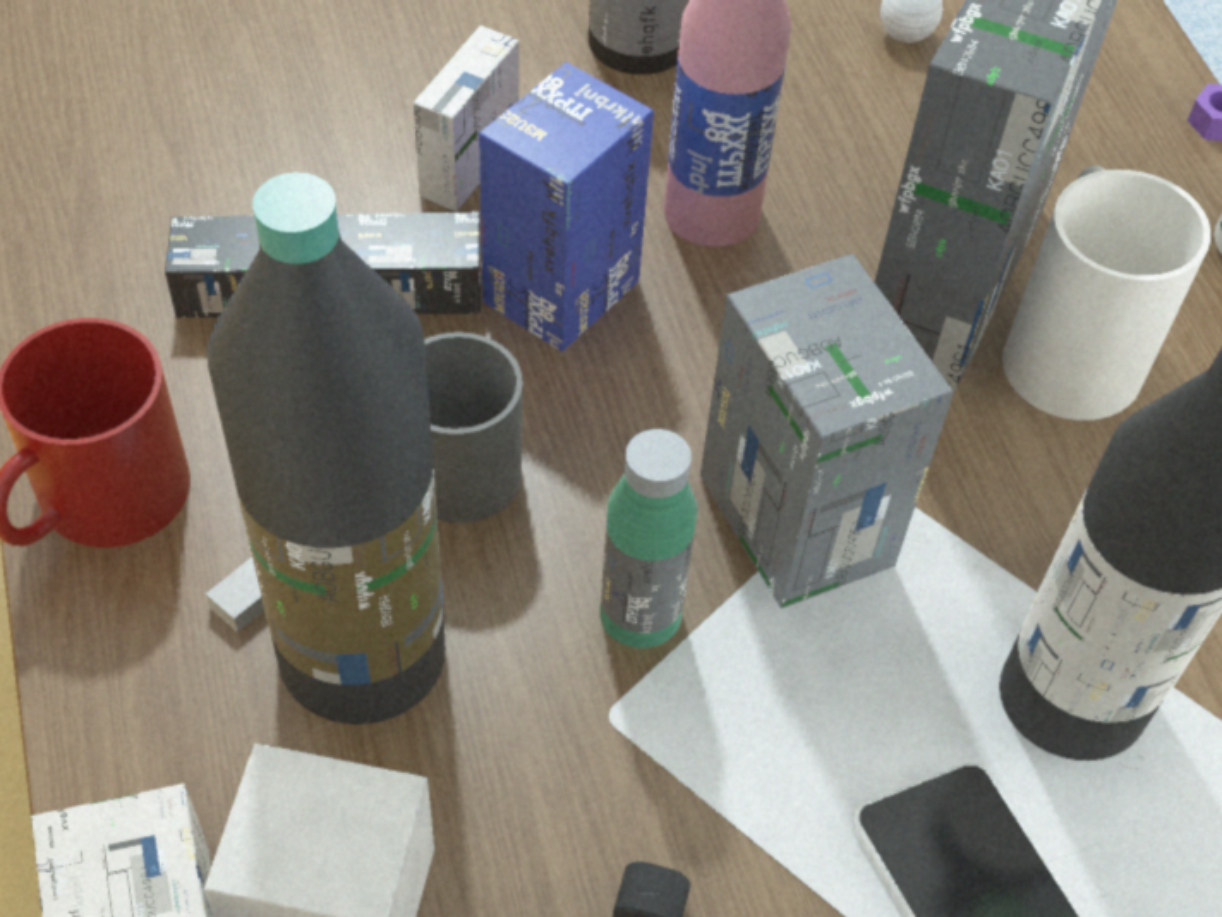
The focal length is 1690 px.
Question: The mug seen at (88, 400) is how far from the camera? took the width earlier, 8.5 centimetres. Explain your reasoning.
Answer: Real size = 8.5 cm (as stated)
Edges: (9, 430), (179, 434)
Apparent size = √((179 − 9)² + (434 − 430)²) = 170 px
Depth = focal length × real size ÷ apparent size = 1690 × 8.5 ÷ 170 = 84.5 cm
